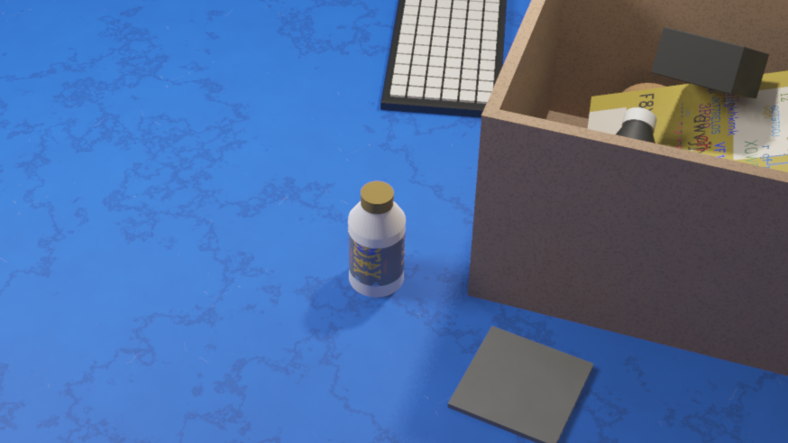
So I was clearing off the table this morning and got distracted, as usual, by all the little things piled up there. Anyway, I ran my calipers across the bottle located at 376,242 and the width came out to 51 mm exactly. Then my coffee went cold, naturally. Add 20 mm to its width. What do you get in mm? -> That would be 71 mm.
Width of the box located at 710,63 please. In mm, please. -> 42 mm
